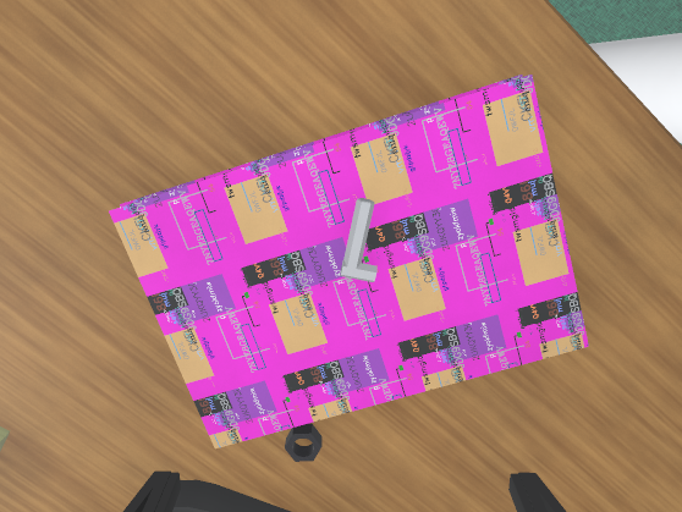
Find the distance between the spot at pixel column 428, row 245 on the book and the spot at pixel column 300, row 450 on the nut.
0.151 metres
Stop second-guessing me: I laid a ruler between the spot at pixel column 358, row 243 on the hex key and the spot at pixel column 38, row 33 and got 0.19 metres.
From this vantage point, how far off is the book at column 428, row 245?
0.295 metres
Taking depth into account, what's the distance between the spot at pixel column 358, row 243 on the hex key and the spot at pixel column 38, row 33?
0.19 metres
